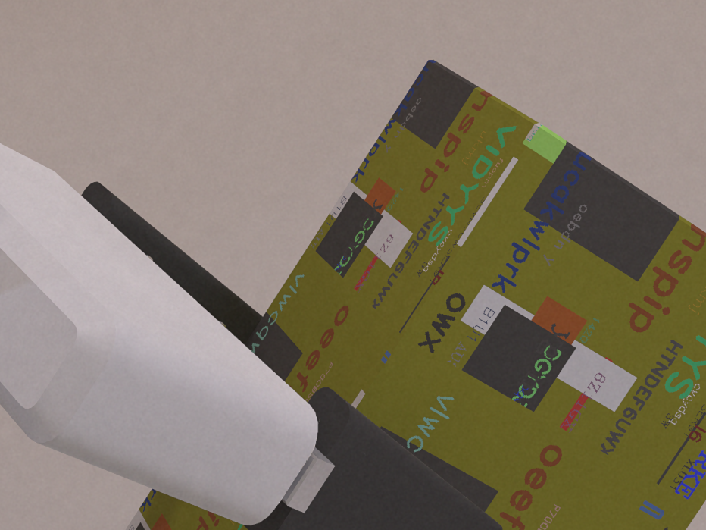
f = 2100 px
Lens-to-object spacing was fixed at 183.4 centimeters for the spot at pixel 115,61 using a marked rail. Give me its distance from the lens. 183.4 centimeters.
